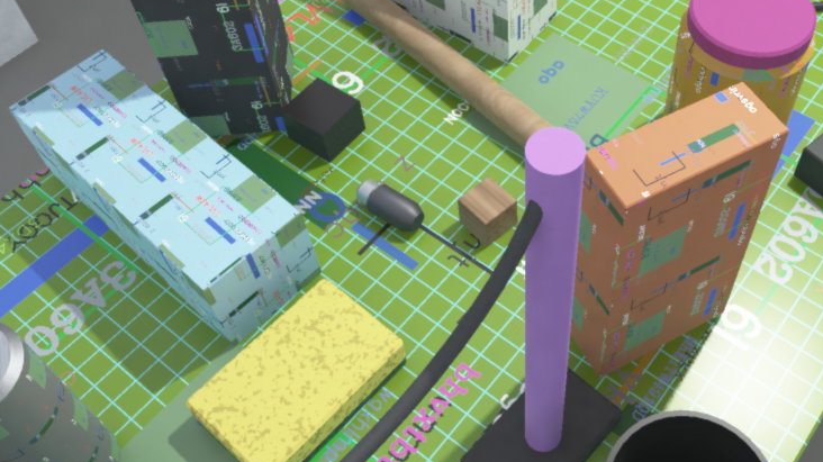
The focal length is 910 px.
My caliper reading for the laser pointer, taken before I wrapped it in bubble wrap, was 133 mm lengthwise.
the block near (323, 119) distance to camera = 636 mm.
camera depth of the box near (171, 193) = 551 mm.
